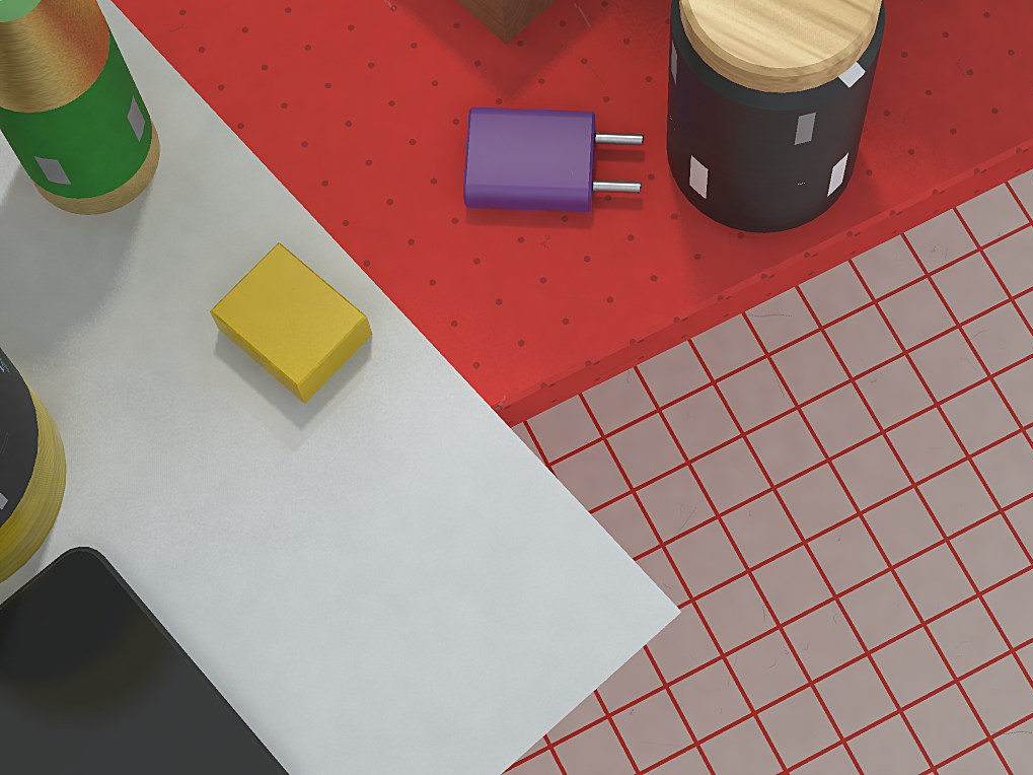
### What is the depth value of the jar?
70.3cm

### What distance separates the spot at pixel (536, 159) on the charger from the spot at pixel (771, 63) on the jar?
13.7cm

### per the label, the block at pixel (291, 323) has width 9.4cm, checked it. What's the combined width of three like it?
28.2cm

